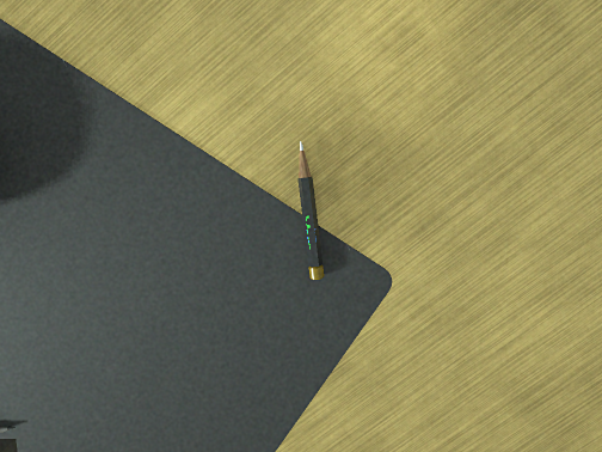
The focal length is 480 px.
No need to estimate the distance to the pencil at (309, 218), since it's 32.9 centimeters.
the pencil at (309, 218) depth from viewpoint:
32.9 centimeters.
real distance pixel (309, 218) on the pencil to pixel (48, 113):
19.6 centimeters.
